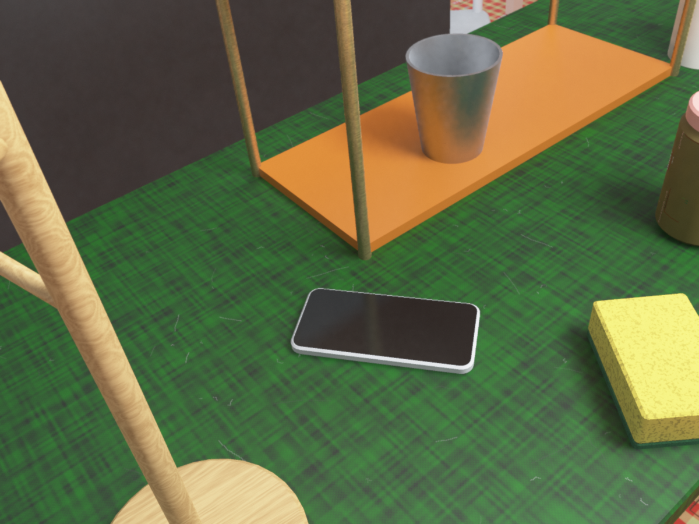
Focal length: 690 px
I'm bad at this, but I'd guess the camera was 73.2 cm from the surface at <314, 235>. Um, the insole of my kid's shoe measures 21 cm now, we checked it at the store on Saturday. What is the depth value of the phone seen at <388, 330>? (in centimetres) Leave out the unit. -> 54
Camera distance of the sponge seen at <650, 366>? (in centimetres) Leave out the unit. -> 45.9
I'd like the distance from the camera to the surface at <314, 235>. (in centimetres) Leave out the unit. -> 64.7
